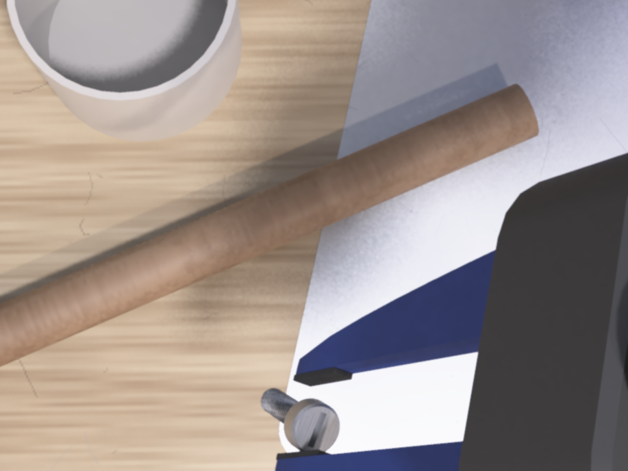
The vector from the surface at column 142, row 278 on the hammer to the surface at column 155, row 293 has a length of 1 centimetre.
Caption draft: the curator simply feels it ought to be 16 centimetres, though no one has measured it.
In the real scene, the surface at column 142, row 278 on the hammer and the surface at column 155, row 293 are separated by 1 centimetre, point to point.
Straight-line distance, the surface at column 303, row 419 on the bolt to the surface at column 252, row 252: 21 centimetres.
